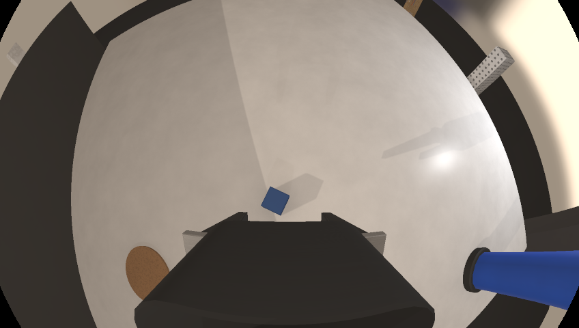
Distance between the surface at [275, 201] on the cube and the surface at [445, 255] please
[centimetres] That's roughly 29.9 cm.
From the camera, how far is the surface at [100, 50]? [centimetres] 39.2 cm, roughly.
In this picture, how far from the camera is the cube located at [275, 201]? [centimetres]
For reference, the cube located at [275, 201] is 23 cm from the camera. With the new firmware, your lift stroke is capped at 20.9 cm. From what you told me, 23 cm.
